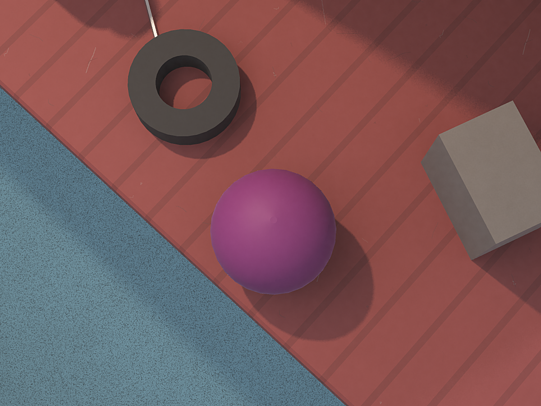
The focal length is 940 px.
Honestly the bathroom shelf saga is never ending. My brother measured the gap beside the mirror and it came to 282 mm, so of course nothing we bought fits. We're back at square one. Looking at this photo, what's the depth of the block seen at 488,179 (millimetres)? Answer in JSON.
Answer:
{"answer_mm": 479}
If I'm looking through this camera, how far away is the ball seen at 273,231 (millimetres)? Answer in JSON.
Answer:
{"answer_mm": 466}
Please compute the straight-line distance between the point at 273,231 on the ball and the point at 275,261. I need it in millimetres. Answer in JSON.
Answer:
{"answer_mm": 16}
